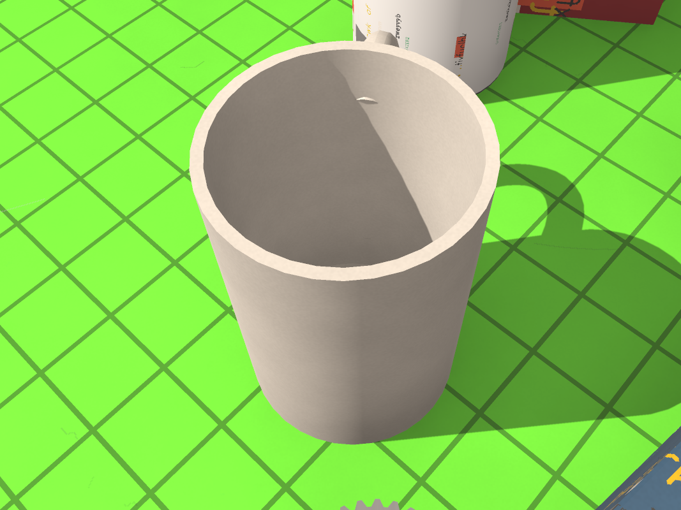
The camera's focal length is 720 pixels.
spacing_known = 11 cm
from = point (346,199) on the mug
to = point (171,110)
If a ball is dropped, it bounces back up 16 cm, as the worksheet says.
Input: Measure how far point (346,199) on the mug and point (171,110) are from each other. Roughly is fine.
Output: 11 cm
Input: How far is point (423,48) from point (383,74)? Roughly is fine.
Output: 10 cm
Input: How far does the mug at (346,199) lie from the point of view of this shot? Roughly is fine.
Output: 21 cm
